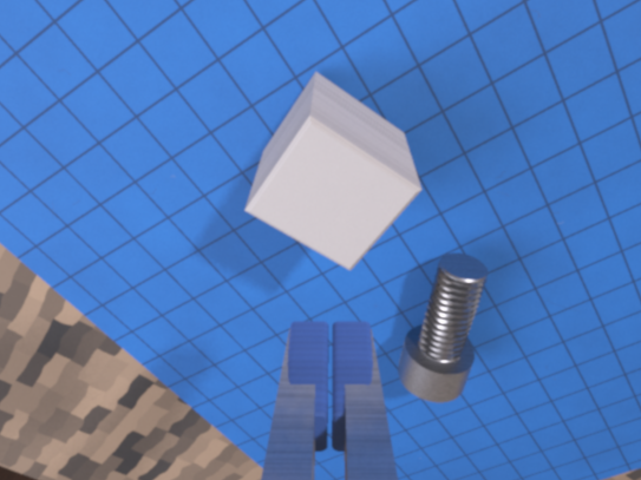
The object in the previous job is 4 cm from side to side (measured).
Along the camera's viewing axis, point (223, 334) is 24 cm out.
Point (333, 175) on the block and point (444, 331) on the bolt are 10 cm apart.
